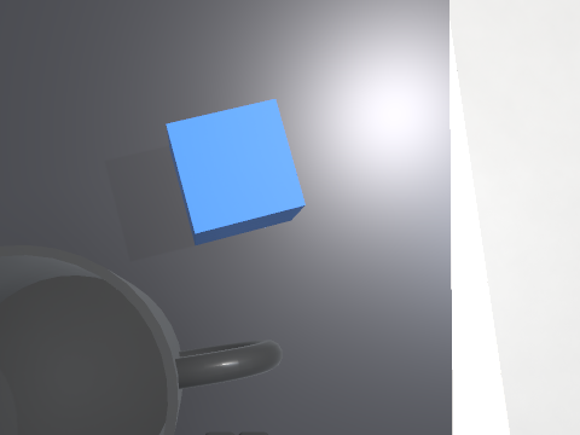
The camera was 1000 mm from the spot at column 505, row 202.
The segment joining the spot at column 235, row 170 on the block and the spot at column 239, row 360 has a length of 78 mm.
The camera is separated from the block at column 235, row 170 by 274 mm.
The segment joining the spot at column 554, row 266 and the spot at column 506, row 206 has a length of 104 mm.
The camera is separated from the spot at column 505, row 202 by 1000 mm.
